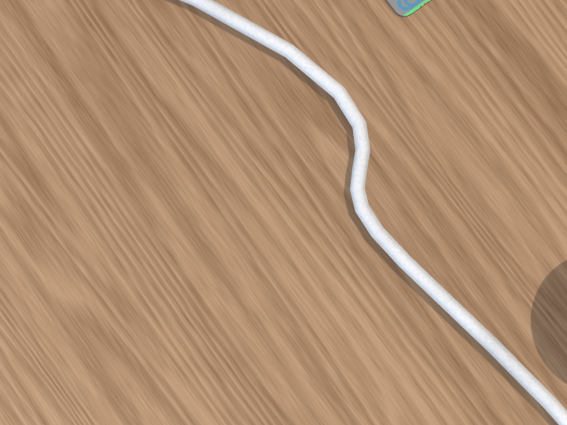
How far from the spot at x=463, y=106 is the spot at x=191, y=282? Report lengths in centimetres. 9.4 cm.
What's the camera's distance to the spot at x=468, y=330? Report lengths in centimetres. 34.4 cm.
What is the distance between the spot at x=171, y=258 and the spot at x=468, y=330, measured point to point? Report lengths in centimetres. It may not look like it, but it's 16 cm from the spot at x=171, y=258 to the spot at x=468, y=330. 16 cm.
